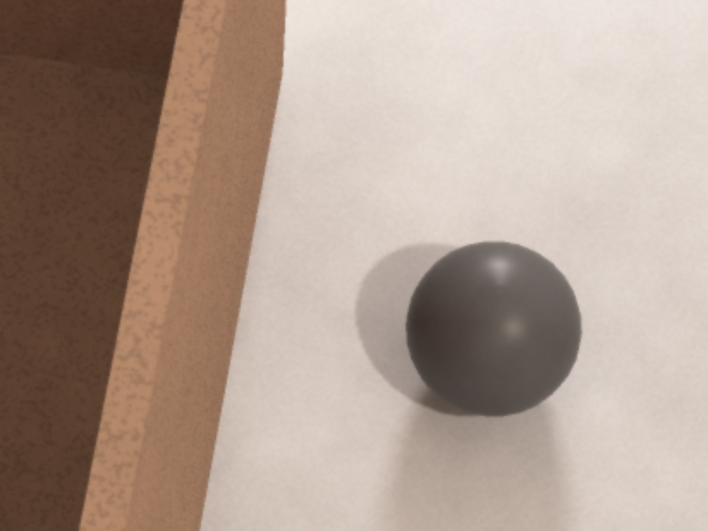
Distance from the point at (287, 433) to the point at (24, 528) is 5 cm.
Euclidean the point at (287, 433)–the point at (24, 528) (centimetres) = 5
